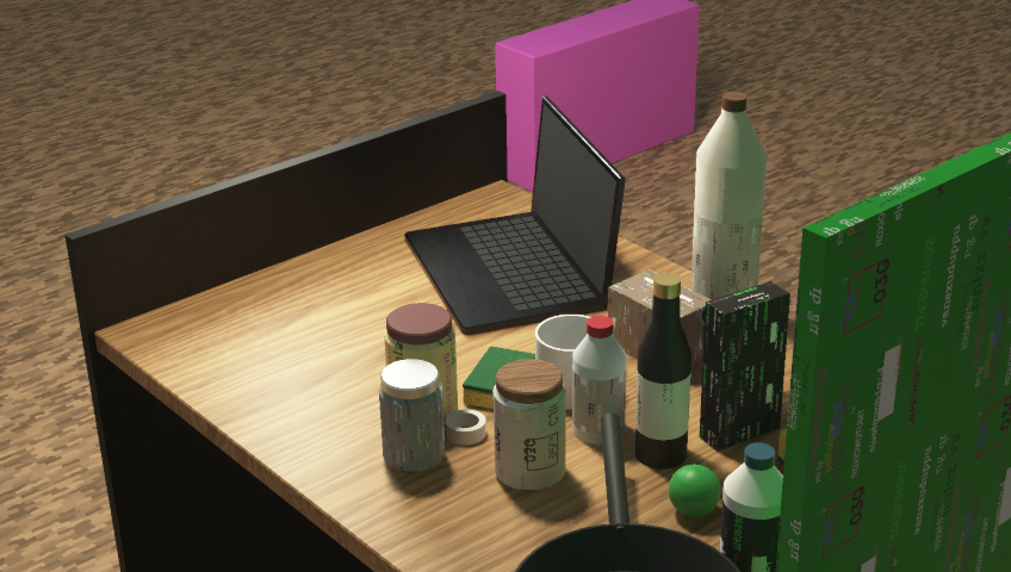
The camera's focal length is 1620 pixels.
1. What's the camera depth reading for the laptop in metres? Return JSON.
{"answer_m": 2.32}
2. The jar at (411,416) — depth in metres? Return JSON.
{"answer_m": 1.81}
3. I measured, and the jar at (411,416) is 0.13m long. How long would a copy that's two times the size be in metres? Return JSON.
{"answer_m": 0.26}
